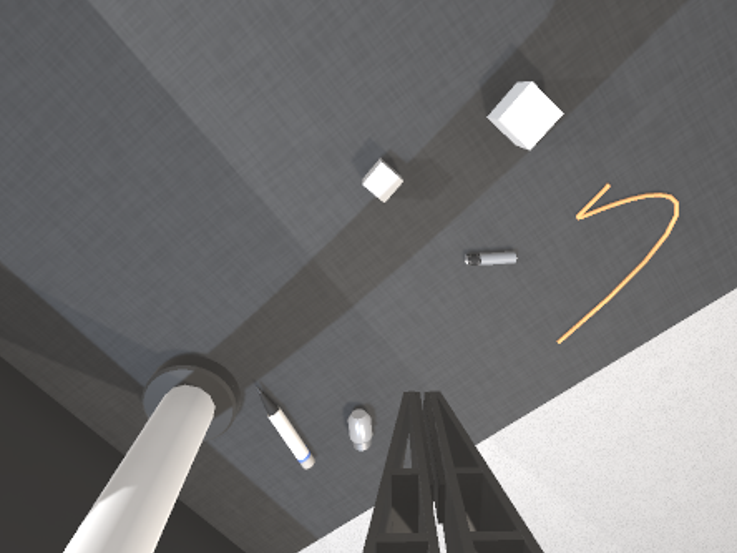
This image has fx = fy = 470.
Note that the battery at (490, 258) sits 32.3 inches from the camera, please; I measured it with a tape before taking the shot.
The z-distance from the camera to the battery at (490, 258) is 32.3 inches.
